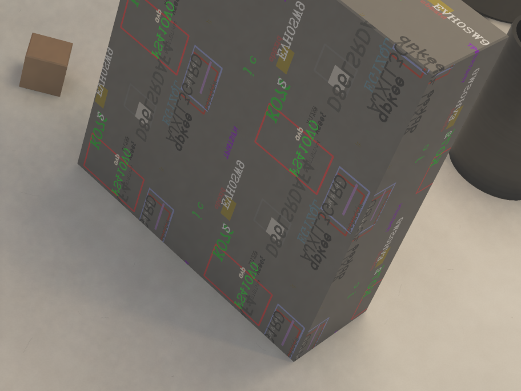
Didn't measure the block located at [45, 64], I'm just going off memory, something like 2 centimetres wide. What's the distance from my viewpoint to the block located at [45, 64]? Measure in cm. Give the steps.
Actual size ~ 2.5 cm
Opposite edges: (24, 59), (66, 69)
Apparent size = sqrt((66 - 24)**2 + (69 - 59)**2) = 43 px
Focal length ~ 1210 px
Distance = focal length * actual size / apparent size = 1210 * 2.5 / 43 = 70.3 cm
